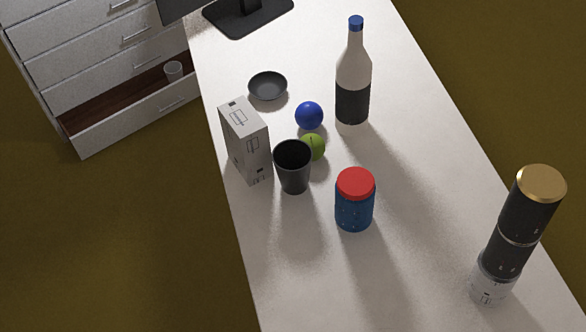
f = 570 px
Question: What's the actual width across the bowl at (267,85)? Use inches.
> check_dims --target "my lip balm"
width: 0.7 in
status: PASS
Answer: About 3.8 in across.

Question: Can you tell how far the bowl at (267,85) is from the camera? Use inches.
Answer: About 55.3 in from the camera.

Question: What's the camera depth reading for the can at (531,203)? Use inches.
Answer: I'd say 30.5 in.

